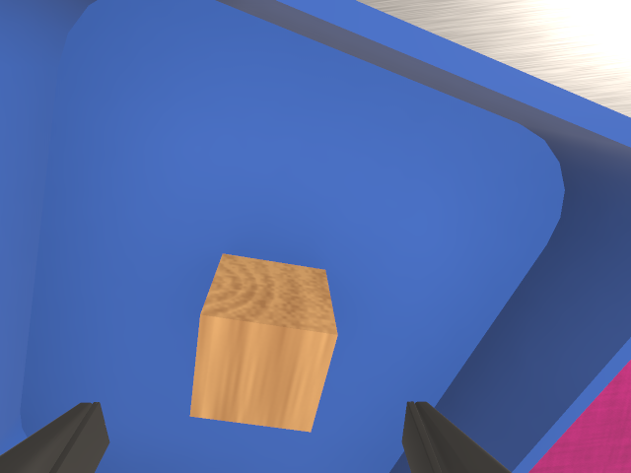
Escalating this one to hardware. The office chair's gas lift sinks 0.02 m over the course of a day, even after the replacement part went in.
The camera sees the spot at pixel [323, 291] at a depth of 0.113 m.
